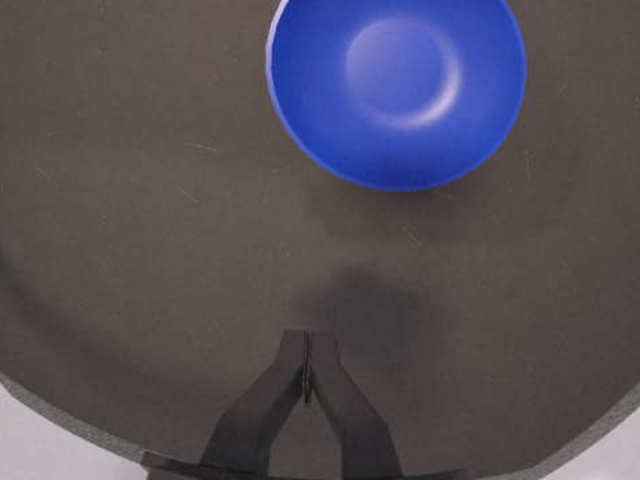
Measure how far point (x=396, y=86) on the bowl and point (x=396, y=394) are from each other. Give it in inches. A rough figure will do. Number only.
14
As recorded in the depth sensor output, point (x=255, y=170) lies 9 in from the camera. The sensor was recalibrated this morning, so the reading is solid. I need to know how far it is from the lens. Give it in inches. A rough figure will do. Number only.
9
